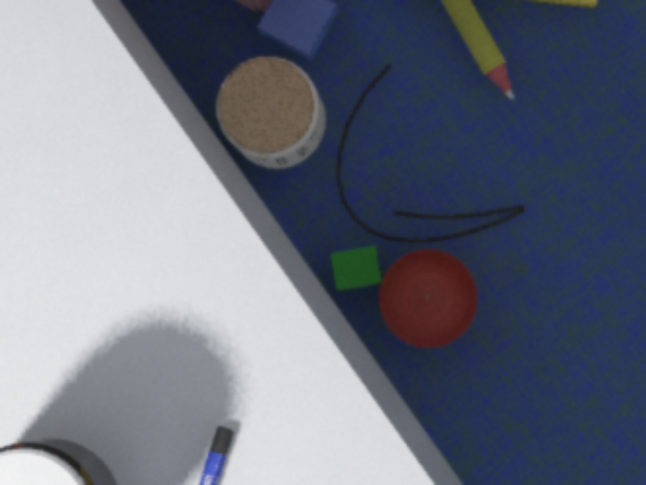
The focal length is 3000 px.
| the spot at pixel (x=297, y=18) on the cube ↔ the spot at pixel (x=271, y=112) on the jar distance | 0.4 ft |
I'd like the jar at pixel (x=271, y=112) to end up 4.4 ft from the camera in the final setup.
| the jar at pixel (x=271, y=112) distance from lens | 6.9 ft |
